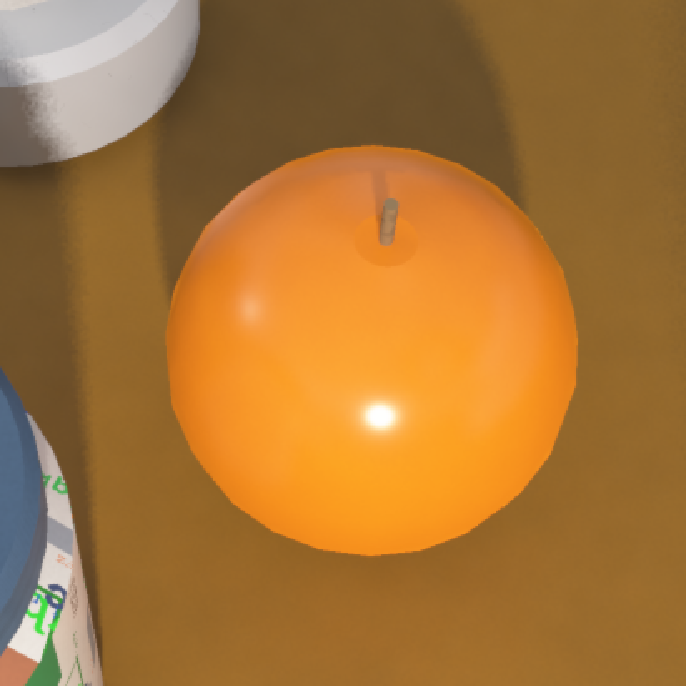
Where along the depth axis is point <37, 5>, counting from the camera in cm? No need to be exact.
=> 34 centimeters
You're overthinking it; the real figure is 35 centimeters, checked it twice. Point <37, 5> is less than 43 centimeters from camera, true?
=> yes
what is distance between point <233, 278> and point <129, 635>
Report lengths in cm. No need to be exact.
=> 8 centimeters
